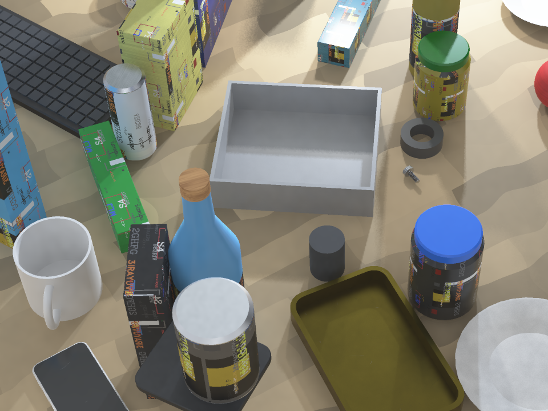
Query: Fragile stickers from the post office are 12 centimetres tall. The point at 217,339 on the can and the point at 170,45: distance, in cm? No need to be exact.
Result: 58 centimetres
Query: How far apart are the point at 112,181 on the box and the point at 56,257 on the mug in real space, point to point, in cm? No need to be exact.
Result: 12 centimetres
